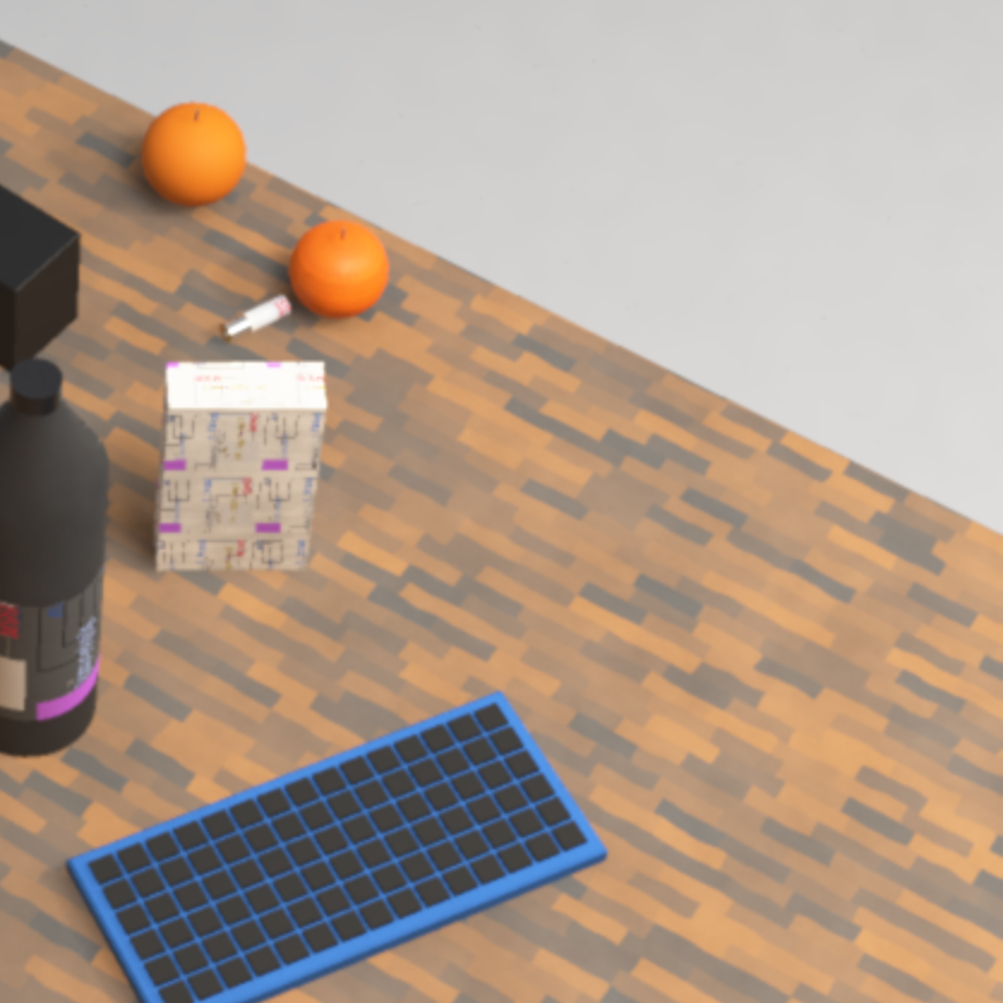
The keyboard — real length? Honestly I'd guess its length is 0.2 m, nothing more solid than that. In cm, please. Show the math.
Depth ≈ 216.8 cm
Endpoints: (114, 951), (553, 771)
Size in the image = sqrt((553 - 114)^2 + (951 - 771)^2) = 474 px
Focal length ≈ 3610 px
True size = depth * size in the image / focal length = 216.8 * 474 / 3610 = 28.5 cm
